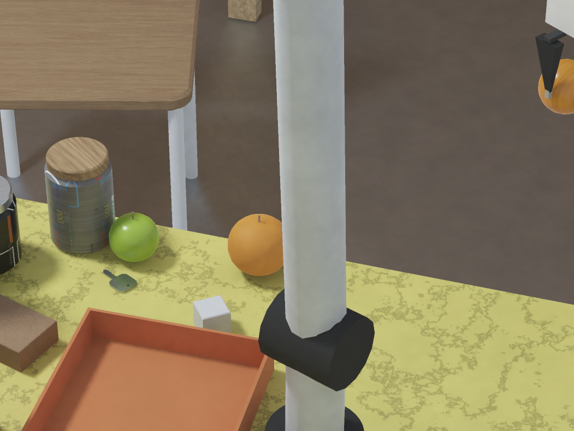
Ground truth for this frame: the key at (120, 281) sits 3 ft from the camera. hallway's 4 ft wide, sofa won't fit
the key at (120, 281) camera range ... 3 ft.
